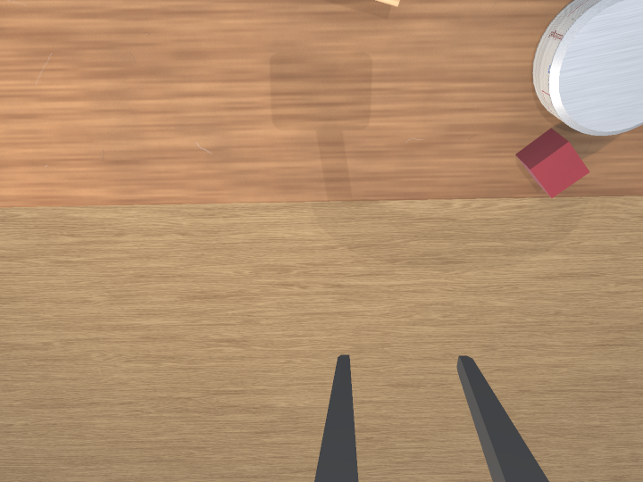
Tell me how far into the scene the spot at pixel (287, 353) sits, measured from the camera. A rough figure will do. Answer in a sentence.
The depth is 147 centimetres.
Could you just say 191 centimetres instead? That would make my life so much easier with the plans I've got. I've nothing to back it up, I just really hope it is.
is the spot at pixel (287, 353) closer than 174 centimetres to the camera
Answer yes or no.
yes
